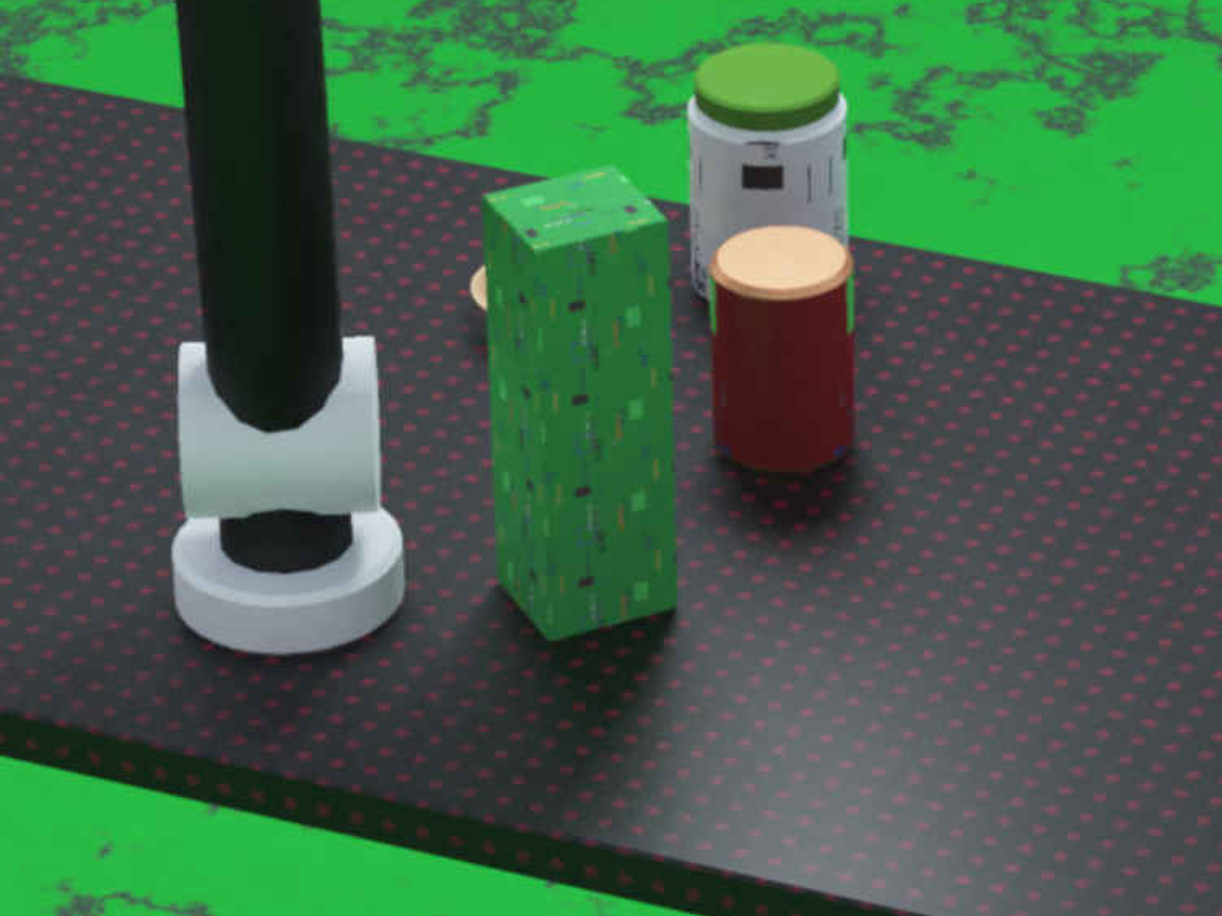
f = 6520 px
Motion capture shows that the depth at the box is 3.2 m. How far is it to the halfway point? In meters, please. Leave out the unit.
1.6
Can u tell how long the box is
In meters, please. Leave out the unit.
0.23
